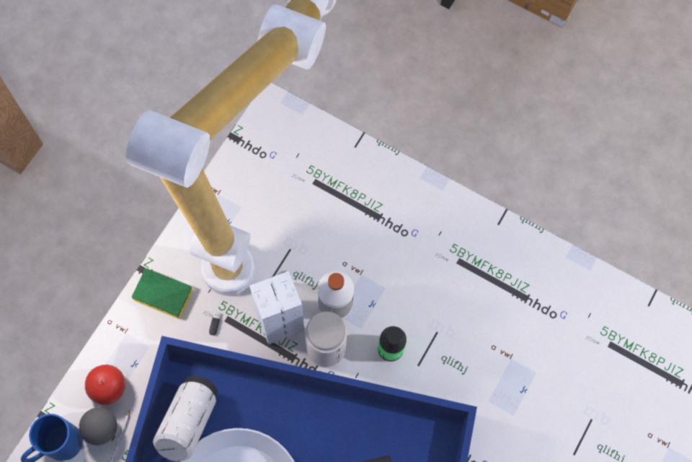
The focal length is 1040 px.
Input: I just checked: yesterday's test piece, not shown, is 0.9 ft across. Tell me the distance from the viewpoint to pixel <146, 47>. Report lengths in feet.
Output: 10.7 ft
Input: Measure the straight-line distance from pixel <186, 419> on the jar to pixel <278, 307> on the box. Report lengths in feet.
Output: 0.9 ft
